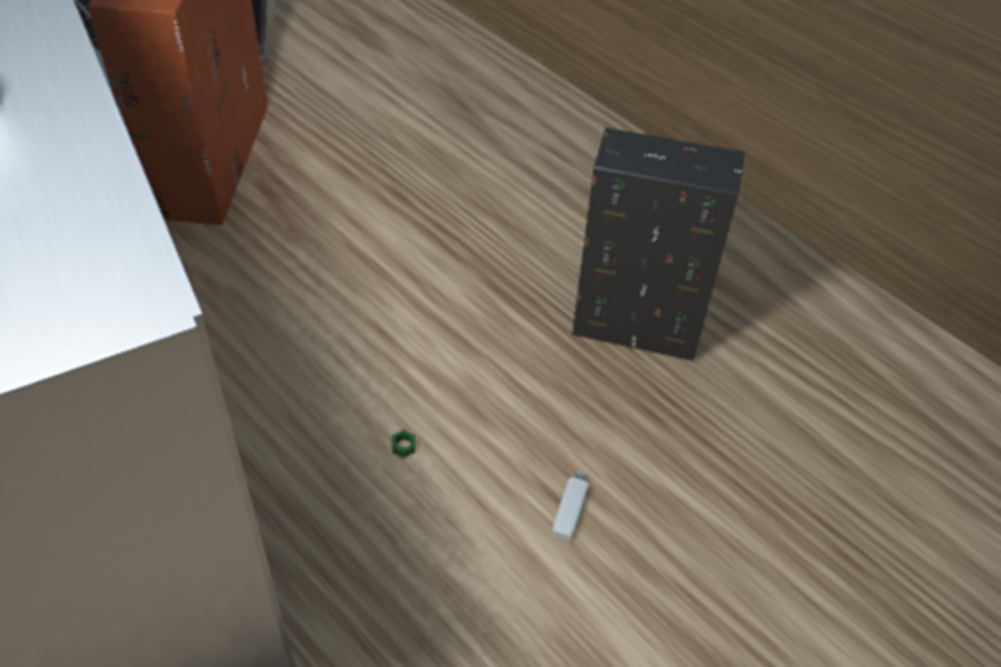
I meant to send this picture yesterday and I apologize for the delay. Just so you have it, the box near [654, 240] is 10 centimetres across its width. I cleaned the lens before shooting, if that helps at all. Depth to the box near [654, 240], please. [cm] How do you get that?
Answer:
Real size = 10.0 cm (from the question)
Edge pixels: (587, 232), (721, 257)
Apparent size = √((721 − 587)² + (257 − 232)²) = 136 px
Focal length ≈ 1090 px
Depth = focal length × real size / apparent size = 1090 × 10.0 / 136 = 80.1 cm
